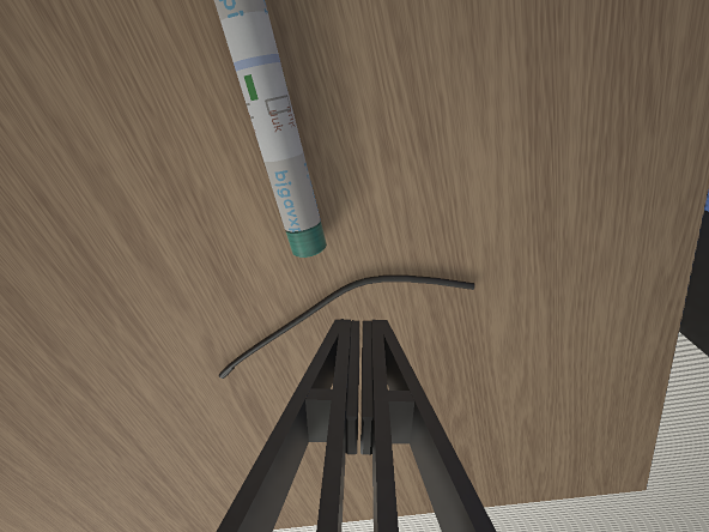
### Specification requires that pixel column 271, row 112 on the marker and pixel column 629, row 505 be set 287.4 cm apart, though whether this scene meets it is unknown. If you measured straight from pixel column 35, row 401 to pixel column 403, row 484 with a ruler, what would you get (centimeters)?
26.8 cm

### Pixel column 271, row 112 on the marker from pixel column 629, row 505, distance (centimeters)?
224 cm

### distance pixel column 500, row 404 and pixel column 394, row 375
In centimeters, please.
18.1 cm

